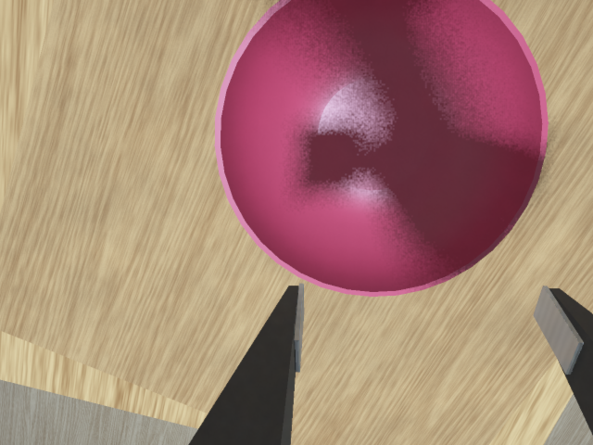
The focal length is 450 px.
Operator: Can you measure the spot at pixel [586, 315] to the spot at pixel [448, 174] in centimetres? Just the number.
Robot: 18.1
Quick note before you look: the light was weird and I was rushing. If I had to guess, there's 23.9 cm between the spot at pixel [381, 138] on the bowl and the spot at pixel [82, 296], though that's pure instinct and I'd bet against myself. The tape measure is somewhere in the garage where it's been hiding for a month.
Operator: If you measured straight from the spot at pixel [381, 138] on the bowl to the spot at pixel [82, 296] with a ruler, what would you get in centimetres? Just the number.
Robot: 23.8
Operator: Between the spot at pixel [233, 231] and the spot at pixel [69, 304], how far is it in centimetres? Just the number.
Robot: 13.7
